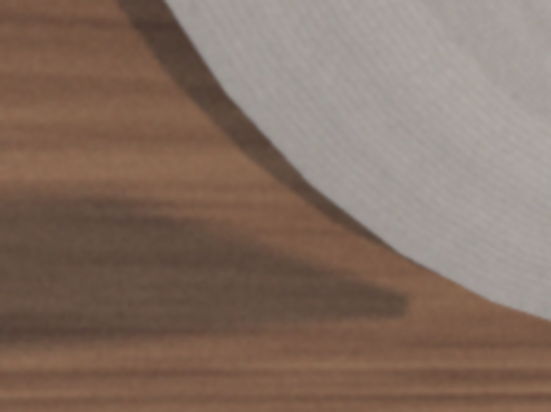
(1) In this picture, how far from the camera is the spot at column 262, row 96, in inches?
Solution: approx. 4.6 inches
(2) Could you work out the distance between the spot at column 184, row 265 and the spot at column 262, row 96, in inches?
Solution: approx. 2 inches
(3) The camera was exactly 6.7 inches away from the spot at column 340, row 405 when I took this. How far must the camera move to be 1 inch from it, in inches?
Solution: 5.7 inches
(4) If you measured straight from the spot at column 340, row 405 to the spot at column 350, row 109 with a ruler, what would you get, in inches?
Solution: approx. 3.2 inches
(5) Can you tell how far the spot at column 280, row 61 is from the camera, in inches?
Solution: approx. 4.5 inches
